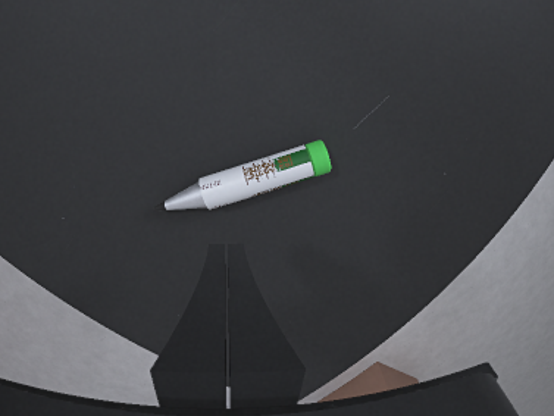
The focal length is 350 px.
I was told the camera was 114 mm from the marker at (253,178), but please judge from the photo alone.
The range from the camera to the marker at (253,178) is 161 mm.
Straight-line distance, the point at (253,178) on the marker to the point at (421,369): 1547 mm.
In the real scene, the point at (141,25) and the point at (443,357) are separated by 1634 mm, point to point.
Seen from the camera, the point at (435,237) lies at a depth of 213 mm.
